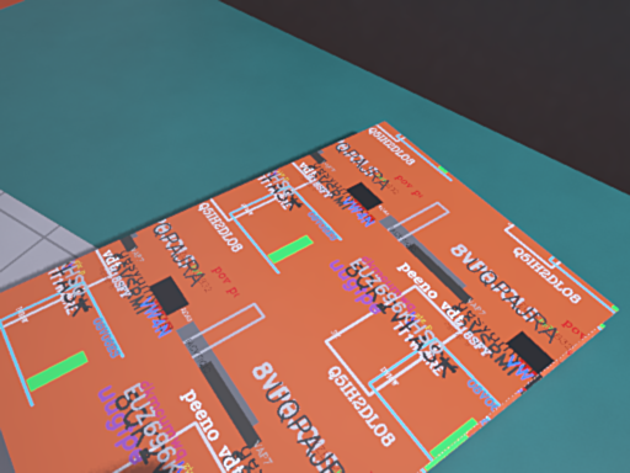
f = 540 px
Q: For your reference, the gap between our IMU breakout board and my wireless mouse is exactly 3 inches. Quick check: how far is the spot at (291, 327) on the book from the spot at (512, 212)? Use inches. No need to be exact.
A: around 5 inches
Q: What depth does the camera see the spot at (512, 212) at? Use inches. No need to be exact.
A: around 11 inches
